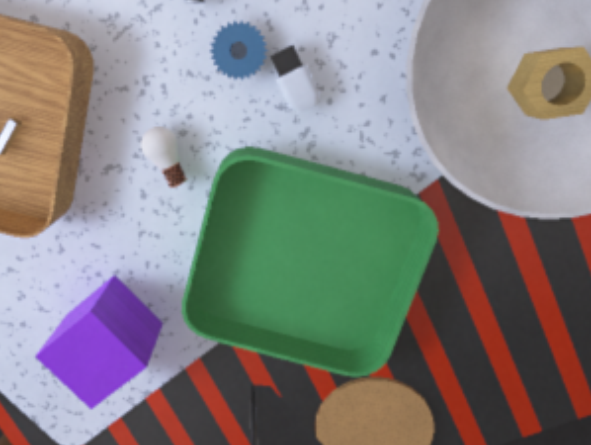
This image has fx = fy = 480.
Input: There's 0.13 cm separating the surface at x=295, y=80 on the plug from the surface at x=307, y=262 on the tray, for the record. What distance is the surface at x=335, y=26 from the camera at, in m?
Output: 0.295 m.
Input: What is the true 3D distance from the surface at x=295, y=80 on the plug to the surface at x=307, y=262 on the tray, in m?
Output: That 0.13 cm doesn't fit this picture. I'd estimate 0.128 m.
